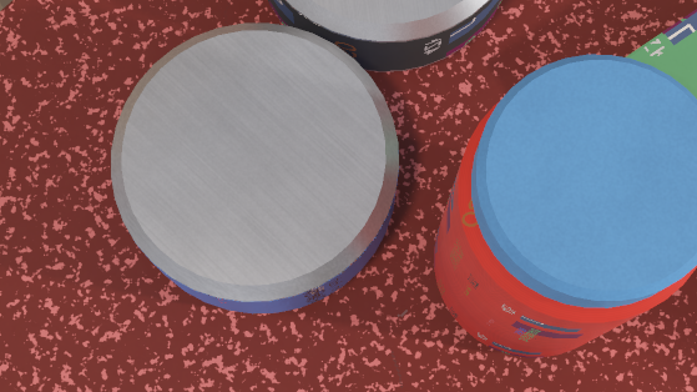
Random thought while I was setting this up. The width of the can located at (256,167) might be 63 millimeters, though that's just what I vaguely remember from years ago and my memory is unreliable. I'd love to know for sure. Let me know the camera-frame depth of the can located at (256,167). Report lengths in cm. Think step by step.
Real size ~ 8.4 cm
Edge pixels: (111, 167), (398, 167)
Apparent size = 398 - 111 = 287 px
Focal length ~ 1120 px
Distance from the camera = focal length * real size / apparent size = 1120 * 8.4 / 287 = 32.8 cm
